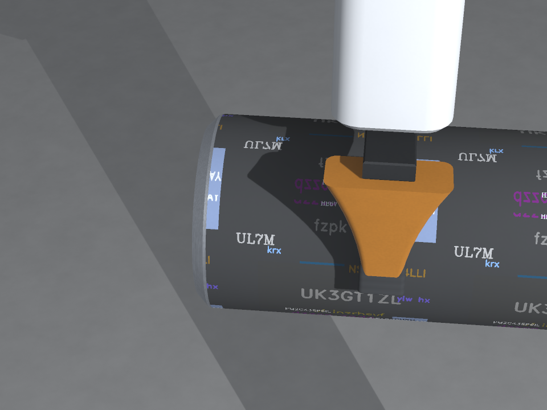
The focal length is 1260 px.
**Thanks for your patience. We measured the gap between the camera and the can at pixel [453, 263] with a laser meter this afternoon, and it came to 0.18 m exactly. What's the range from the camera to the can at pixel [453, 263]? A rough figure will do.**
0.18 m

